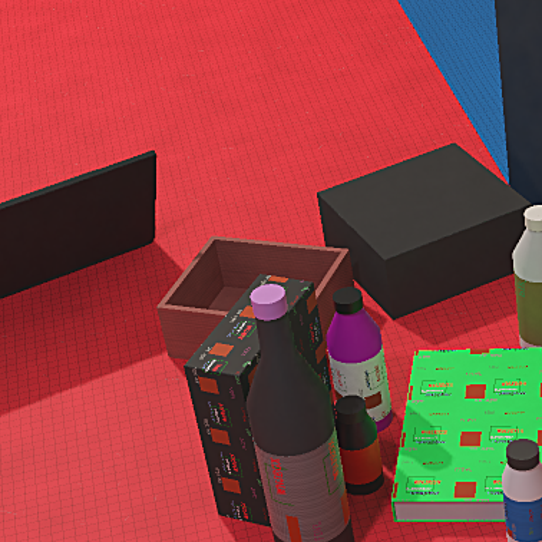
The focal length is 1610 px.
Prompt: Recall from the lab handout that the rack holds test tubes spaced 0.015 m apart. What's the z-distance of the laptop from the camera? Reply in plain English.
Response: Approximately 1.92 m.

